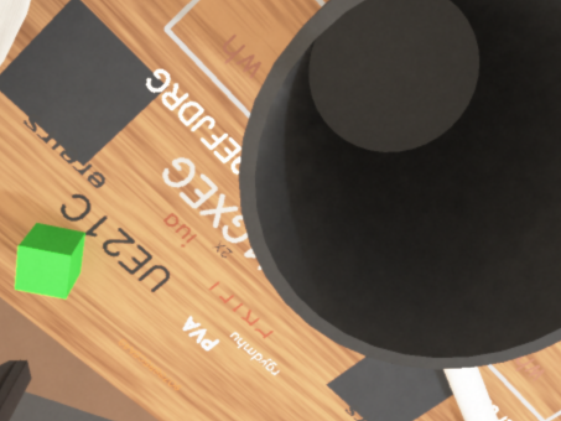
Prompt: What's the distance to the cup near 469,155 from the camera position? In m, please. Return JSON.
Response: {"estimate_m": 0.191}

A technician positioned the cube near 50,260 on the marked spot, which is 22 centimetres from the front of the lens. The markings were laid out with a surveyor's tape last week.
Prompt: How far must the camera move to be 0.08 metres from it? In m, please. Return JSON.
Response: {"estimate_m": 0.14}

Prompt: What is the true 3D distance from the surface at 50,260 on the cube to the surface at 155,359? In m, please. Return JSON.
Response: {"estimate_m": 0.064}

